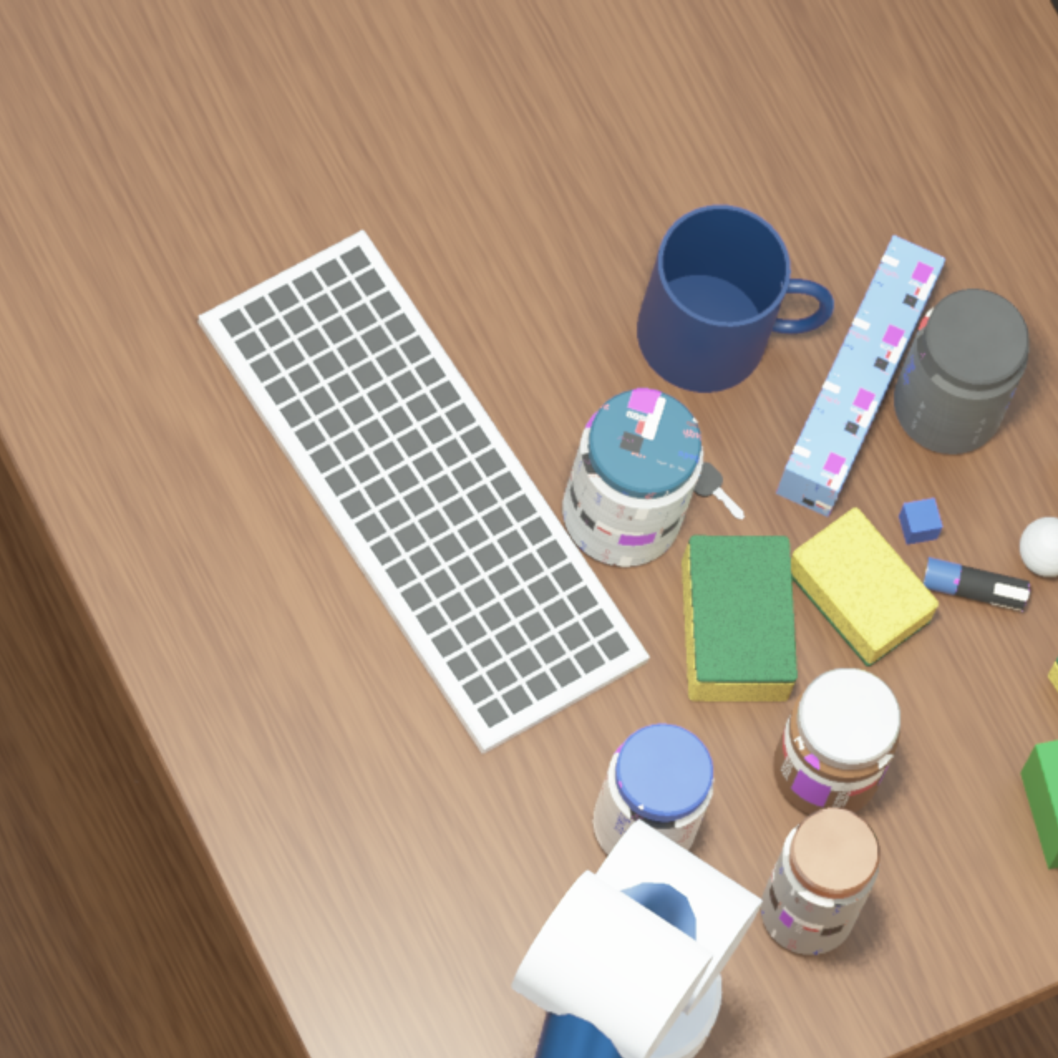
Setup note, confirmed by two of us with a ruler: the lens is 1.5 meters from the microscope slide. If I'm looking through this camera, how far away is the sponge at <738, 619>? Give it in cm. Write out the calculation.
Actual size ≈ 11.1 cm
Endpoints: (735, 535), (743, 699)
Size in the image = sqrt((743 - 735)^2 + (699 - 535)^2) = 164 px
Focal length ≈ 6480 px
Distance = focal length * actual size / size in the image = 6480 * 11.1 / 164 = 438.6 cm
